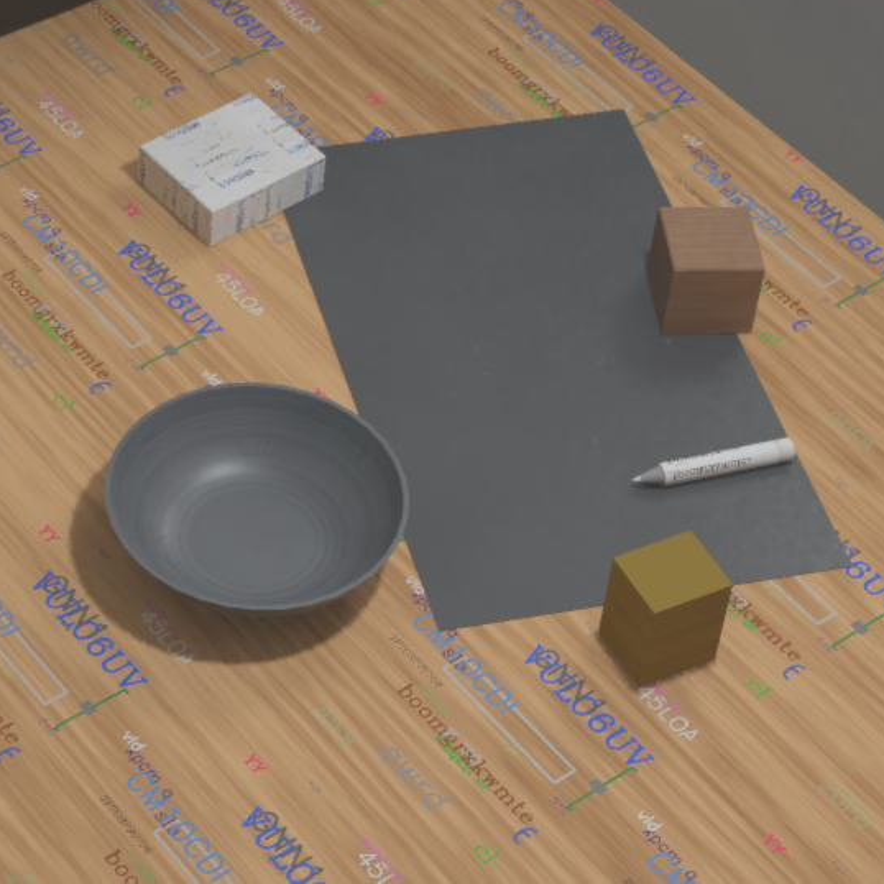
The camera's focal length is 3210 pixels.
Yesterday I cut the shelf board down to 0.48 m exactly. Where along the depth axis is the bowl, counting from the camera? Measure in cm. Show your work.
Physical size ≈ 16.2 cm
Edges: (105, 500), (408, 500)
Apparent size = 408 - 105 = 303 px
Depth = focal length · physical size / apparent size = 3210 · 16.2 / 303 = 171.6 cm
